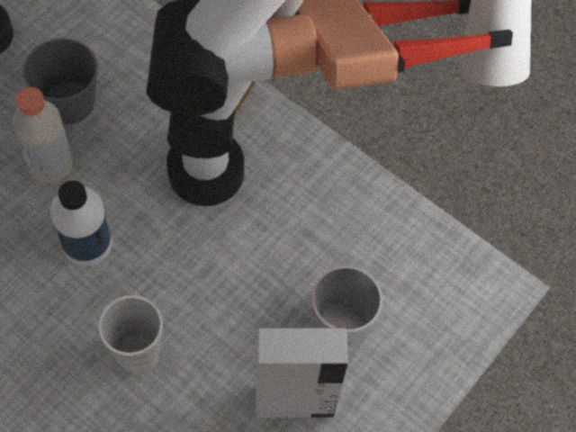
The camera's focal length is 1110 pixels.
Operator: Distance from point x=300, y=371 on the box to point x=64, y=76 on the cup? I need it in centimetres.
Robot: Roughly 54.5cm.
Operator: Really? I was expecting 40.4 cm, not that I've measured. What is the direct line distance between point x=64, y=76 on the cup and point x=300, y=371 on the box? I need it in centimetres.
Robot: Roughly 54.5cm.
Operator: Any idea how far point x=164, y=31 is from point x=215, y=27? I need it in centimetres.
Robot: Roughly 5cm.
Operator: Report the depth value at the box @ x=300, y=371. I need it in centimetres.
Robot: Roughly 108.6cm.
